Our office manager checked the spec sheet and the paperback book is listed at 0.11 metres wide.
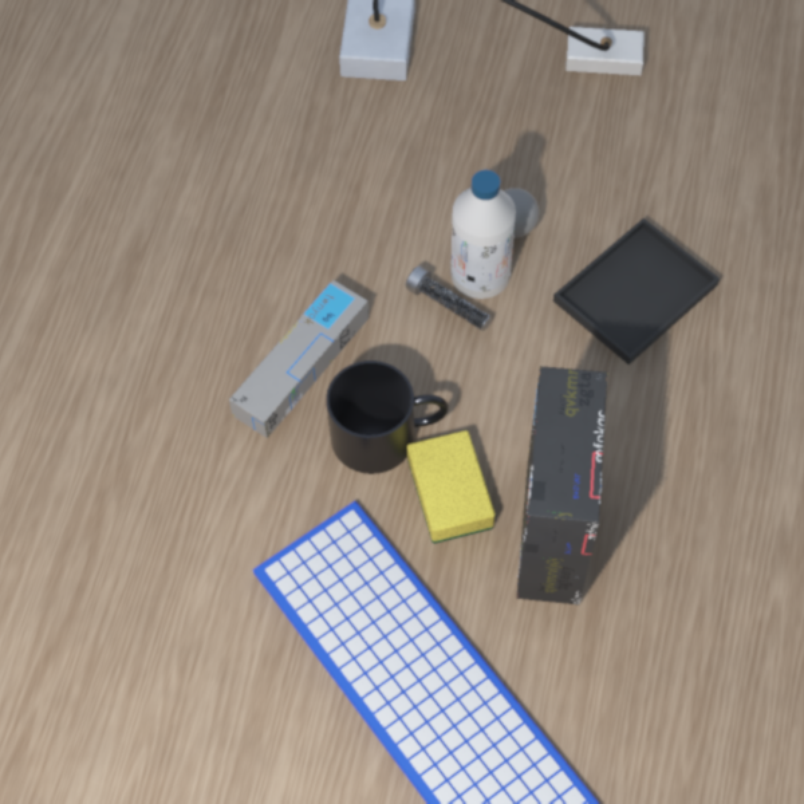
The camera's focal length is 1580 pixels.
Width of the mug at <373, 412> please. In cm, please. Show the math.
Distance ≈ 165.0 cm
Edge pixels: (334, 376), (407, 444)
Apparent size = √((407 − 334)² + (444 − 376)²) = 100 px
Physical size = distance × apparent size / focal length = 165.0 × 100 / 1580 = 10.4 cm
